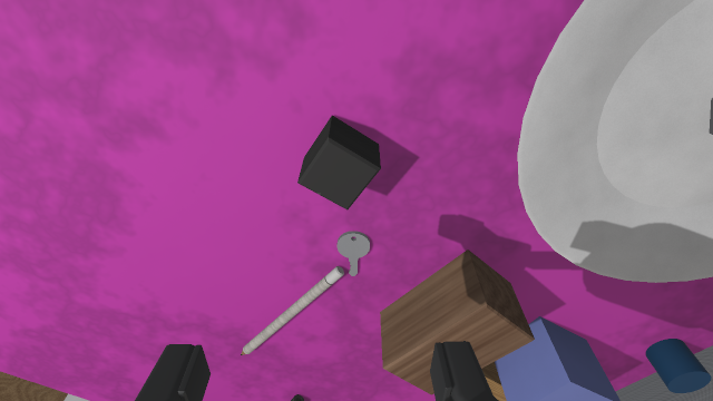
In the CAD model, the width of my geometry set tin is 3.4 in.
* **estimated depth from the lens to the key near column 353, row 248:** 11 in
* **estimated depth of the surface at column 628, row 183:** 9.6 in
